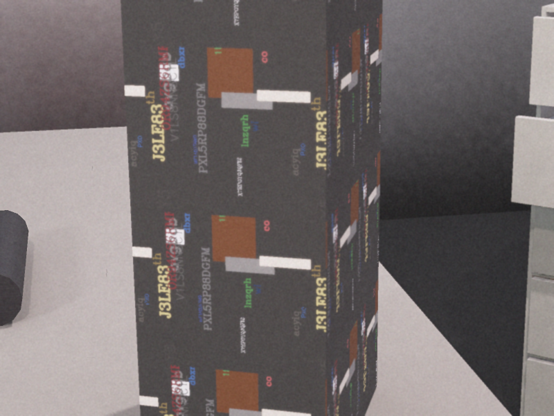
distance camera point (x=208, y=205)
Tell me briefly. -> Depth: 360 mm.
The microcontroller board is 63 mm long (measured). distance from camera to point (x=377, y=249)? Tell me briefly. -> 451 mm.
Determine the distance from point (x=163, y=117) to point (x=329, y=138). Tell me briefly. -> Somewhere around 52 mm.
